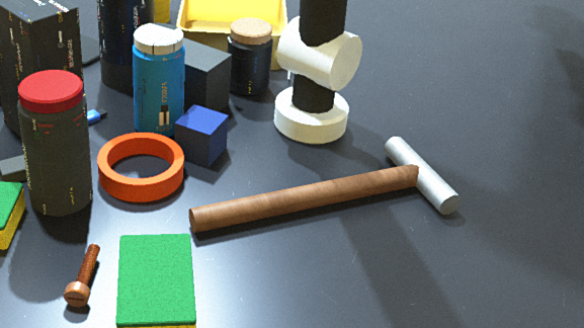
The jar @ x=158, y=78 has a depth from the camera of 76cm.
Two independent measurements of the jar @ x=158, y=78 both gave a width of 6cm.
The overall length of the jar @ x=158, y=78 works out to 14cm.
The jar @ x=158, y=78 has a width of 6cm.
